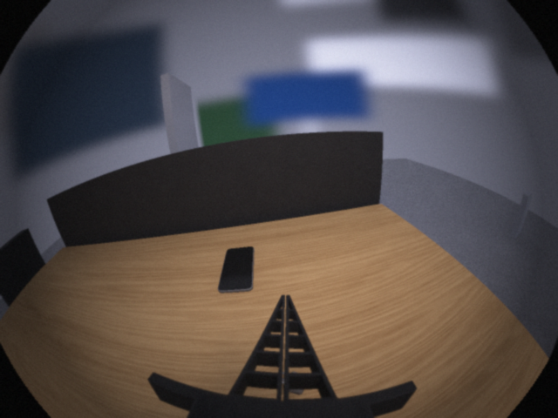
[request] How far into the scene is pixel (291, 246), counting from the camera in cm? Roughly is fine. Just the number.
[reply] 48
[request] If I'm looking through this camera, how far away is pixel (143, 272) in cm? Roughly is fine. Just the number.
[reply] 41
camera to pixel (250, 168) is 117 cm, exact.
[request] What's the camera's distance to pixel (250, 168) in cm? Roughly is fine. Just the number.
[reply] 117
